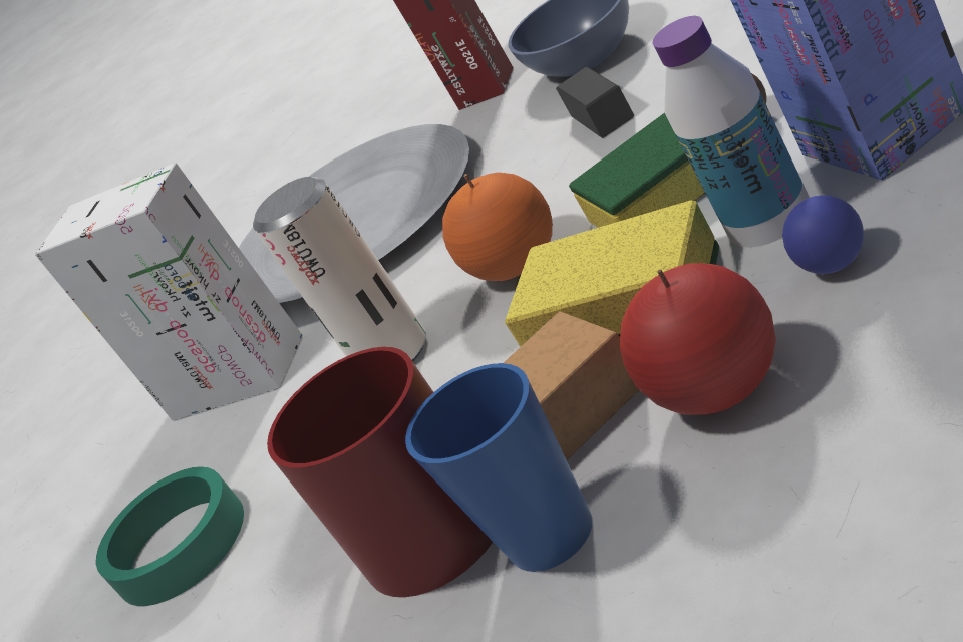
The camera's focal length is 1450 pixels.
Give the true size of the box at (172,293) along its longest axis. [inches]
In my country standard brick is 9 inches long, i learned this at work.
6.8
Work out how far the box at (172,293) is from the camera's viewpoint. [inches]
38.2
